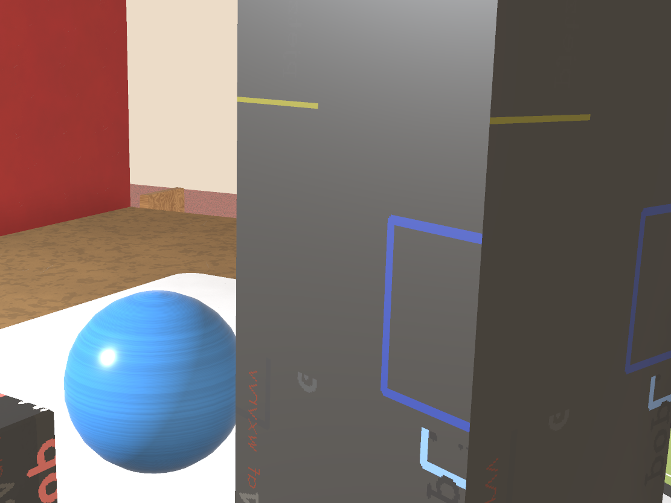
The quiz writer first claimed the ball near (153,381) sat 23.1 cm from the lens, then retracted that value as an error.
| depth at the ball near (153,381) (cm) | 31 |
